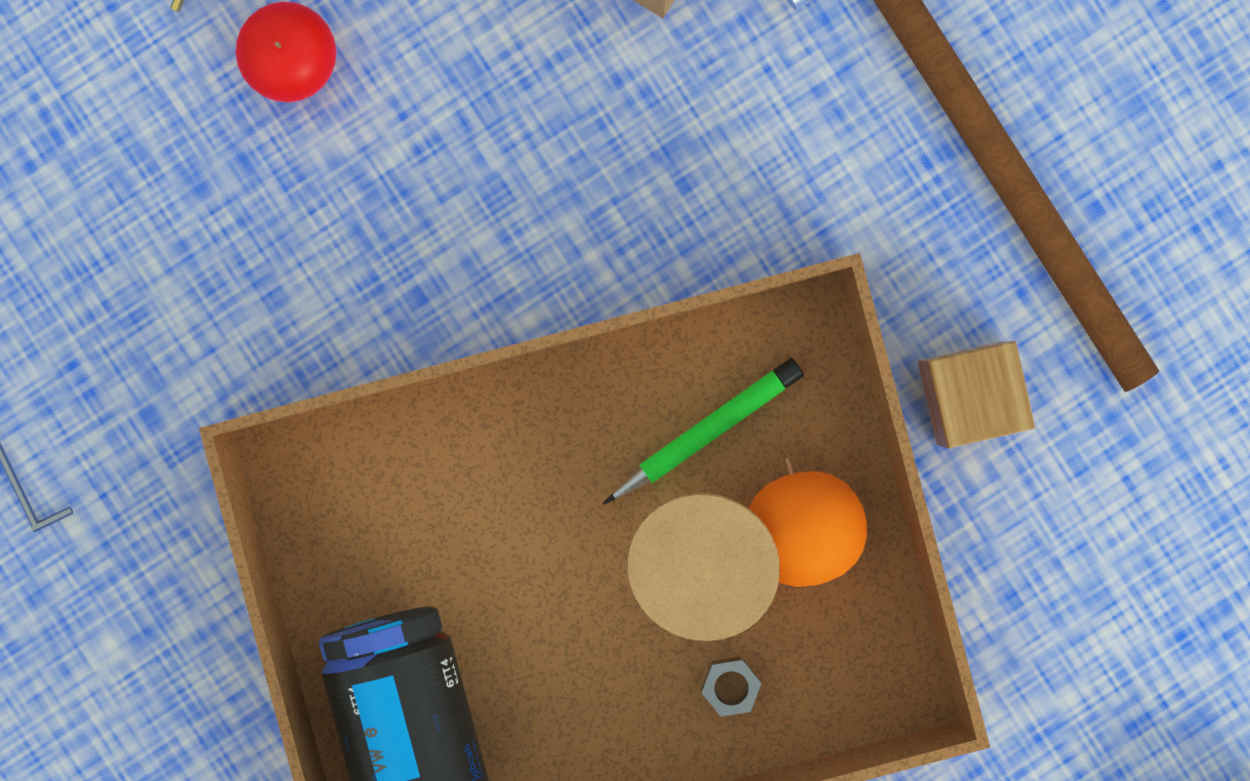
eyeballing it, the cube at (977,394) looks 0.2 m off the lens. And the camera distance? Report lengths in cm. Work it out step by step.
Real size ≈ 5.8 cm
Edges: (928, 405), (1024, 383)
Apparent size = √((1024 − 928)² + (405 − 383)²) = 98 px
Focal length ≈ 2350 px
Depth = focal length × real size / apparent size = 2350 × 5.8 / 98 = 139.1 cm
